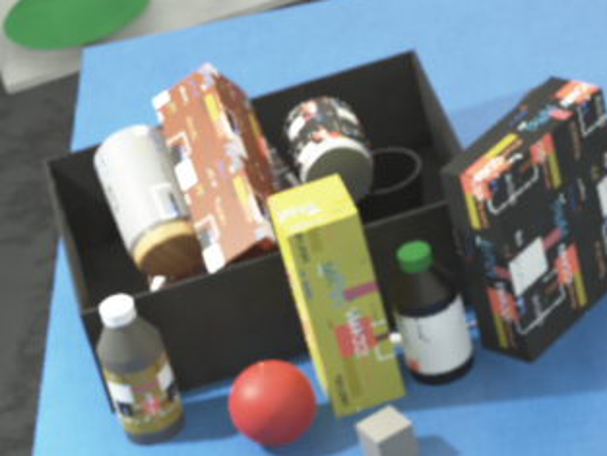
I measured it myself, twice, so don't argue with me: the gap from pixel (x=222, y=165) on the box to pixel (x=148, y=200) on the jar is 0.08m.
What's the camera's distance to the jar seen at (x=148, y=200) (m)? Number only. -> 2.84
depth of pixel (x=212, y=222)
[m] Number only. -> 2.82
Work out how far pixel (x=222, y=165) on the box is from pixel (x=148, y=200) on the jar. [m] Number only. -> 0.08
